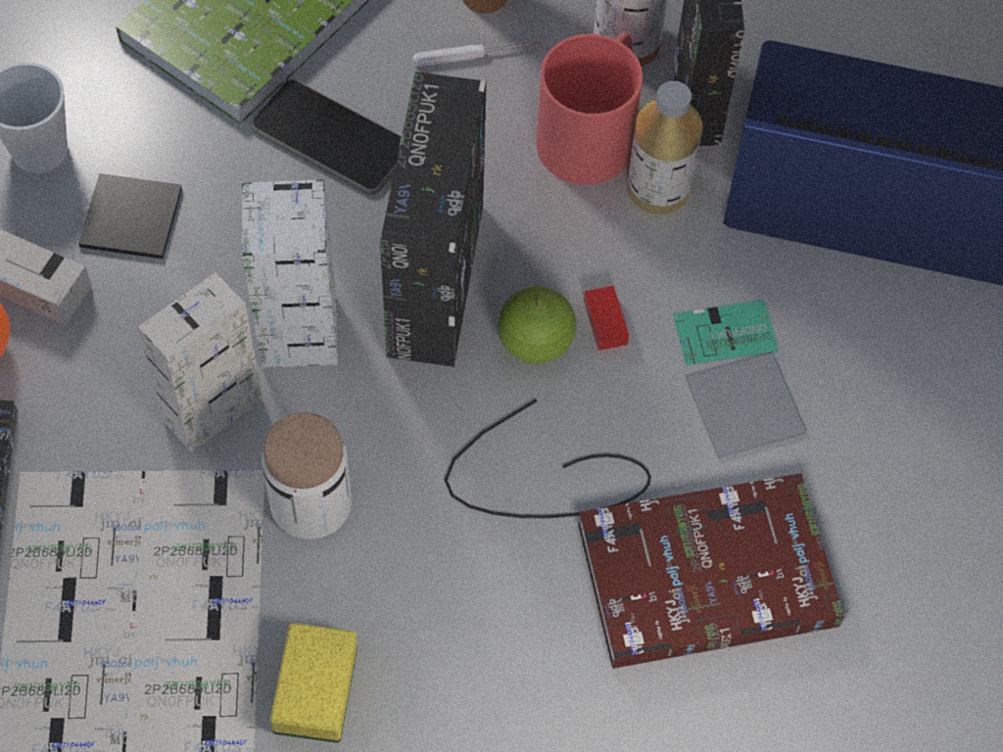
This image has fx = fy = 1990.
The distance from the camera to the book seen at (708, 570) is 166 centimetres.
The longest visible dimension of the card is 9 centimetres.
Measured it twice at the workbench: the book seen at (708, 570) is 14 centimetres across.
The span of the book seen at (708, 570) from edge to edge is 14 centimetres.
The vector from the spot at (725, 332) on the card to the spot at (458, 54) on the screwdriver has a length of 39 centimetres.
